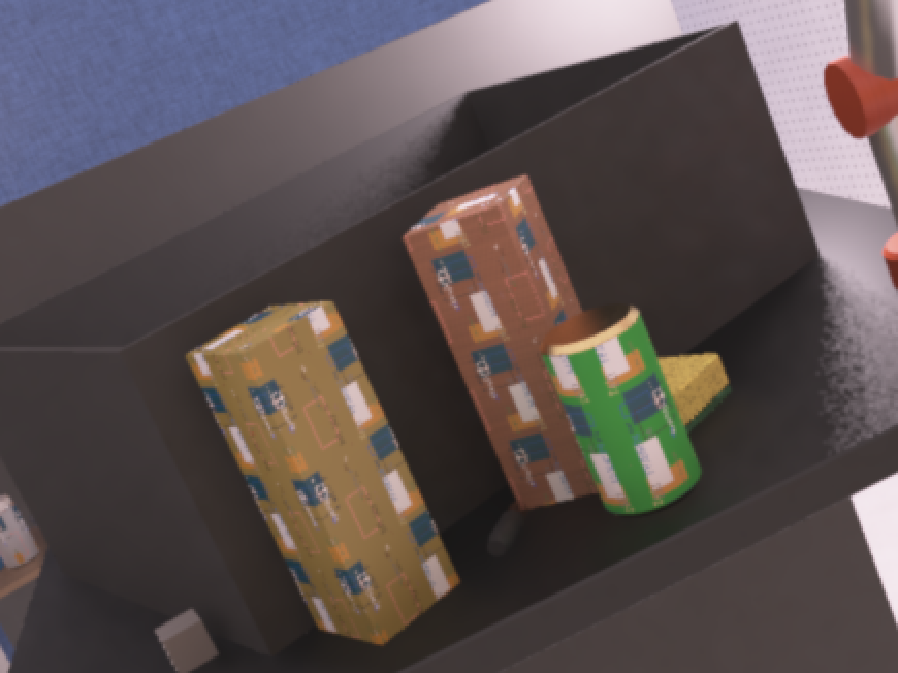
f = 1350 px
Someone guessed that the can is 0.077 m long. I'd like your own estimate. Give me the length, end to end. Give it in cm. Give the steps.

Distance ≈ 84.0 cm
Edge pixels: (582, 312), (661, 510)
Size in pixels = sqrt((661 - 582)^2 + (510 - 312)^2) = 213 px
Real size = distance * size in pixels / focal length = 84.0 * 213 / 1350 = 13.3 cm
